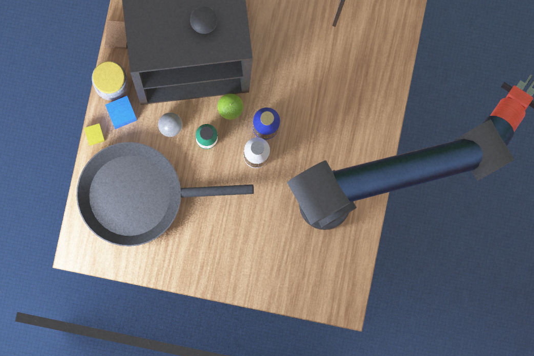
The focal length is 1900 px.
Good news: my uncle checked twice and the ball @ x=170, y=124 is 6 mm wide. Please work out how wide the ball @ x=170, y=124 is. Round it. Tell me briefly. 6 mm can't be right. It looks like about 6 cm.
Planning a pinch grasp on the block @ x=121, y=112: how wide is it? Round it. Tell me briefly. Looks like 5 cm.
